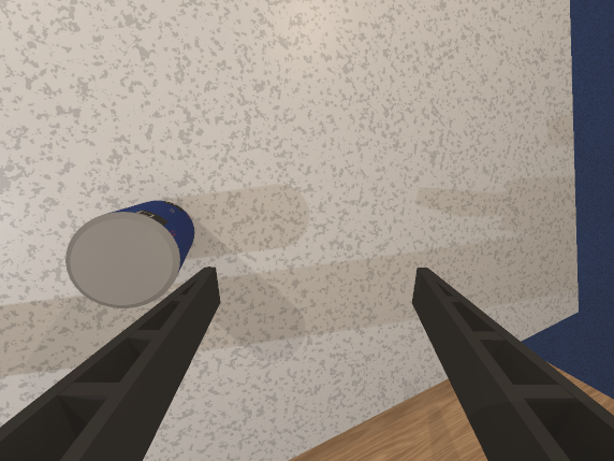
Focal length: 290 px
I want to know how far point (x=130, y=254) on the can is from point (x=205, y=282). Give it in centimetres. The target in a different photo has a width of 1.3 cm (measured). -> 11.2
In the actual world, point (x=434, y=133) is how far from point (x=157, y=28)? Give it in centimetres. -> 33.3
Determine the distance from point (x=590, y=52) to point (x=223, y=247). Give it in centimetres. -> 194.4
